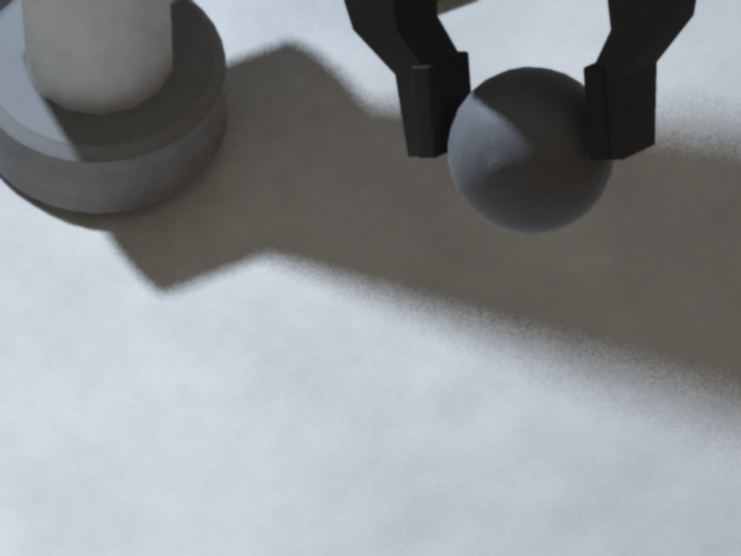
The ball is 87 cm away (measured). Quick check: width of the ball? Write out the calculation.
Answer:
Depth ~ 87.0 cm (from the question)
Edge pixels: (454, 182), (587, 127)
Size in the image = sqrt((587 - 454)**2 + (182 - 127)**2) = 144 px
Focal length ~ 4480 px
Actual size = depth * size in the image / focal length = 87.0 * 144 / 4480 = 2.8 cm
